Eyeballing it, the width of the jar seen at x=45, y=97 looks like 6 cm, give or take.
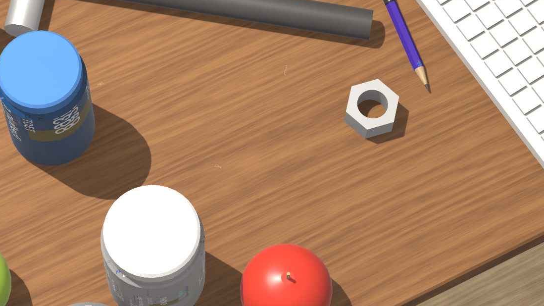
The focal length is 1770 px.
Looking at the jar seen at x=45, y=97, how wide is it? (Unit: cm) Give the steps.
Depth ≈ 130.7 cm
Edge pixels: (2, 108), (89, 87)
Apparent size = √((89 - 2)² + (108 - 87)²) = 89 px
Actual size = depth · apparent size / focal length = 130.7 · 89 / 1770 = 6.6 cm
